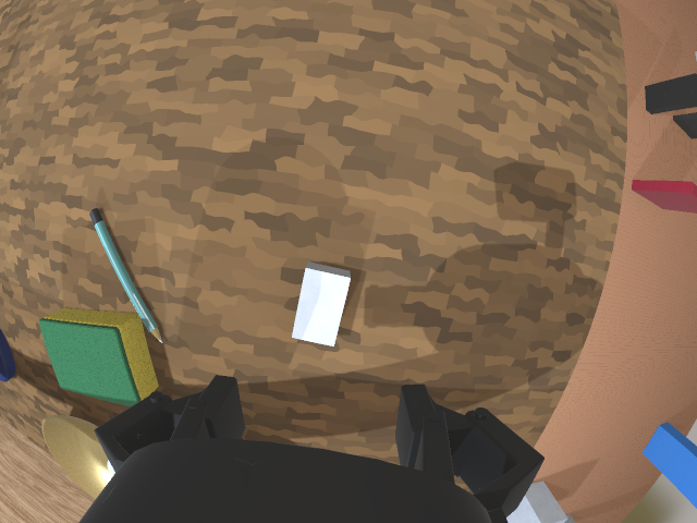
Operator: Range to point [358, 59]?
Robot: Approximately 18.6 centimetres.
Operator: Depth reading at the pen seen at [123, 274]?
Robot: I'd say 20.3 centimetres.
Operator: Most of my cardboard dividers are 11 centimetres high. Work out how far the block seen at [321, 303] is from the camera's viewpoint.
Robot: The camera is 19.9 centimetres from the block seen at [321, 303].
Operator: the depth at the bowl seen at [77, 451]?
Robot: It's roughly 24 centimetres from the lens.
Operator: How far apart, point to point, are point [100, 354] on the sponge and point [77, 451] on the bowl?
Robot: Close to 24.4 centimetres.
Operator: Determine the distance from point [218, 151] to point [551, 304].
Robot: 29.4 centimetres or so.
